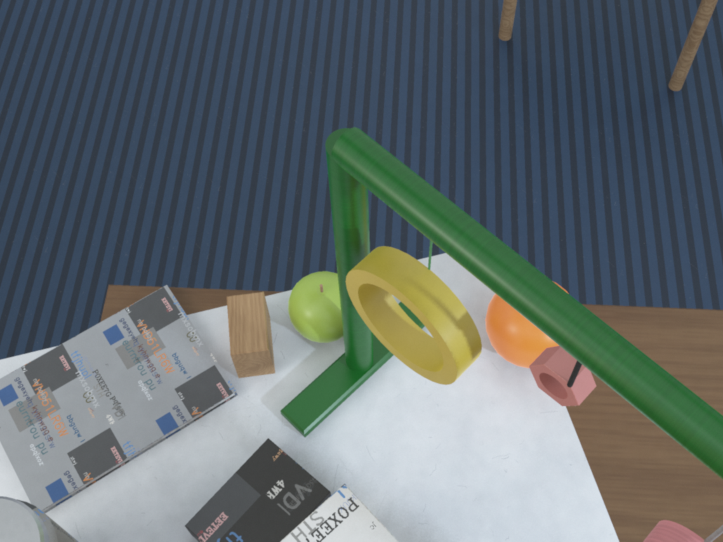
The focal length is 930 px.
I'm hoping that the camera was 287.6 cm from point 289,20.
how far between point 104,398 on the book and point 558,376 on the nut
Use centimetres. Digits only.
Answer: 43.1
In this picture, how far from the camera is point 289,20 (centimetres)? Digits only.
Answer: 207.7
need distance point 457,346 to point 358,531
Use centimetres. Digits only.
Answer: 15.2
